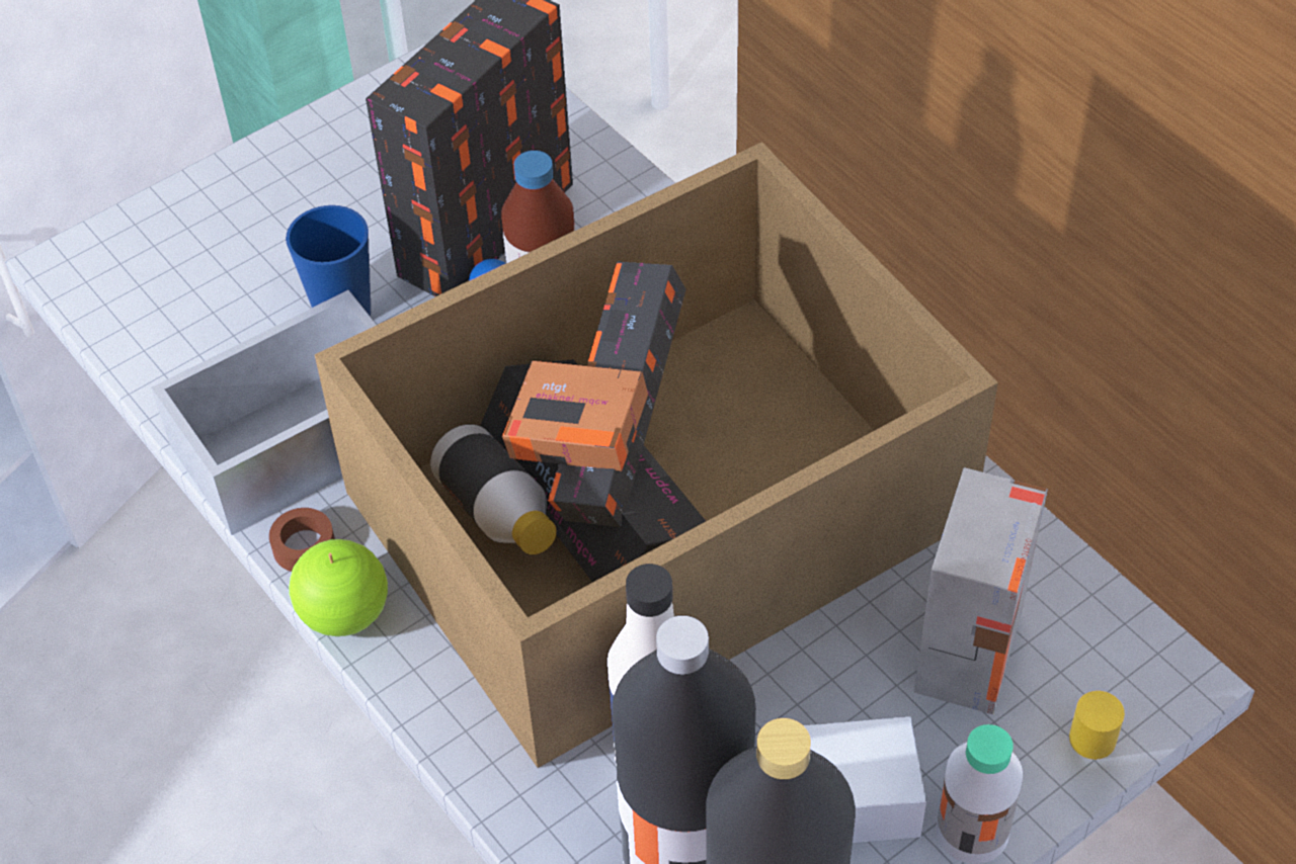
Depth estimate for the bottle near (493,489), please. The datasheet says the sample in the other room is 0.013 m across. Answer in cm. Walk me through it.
Physical span ≈ 5.3 cm
Opposite edges: (470, 516), (521, 467)
Span in pixels = √((521 − 470)² + (516 − 467)²) = 71 px
Focal length ≈ 2090 px
Depth = focal length × physical span / span in pixels = 2090 × 5.3 / 71 = 156.0 cm
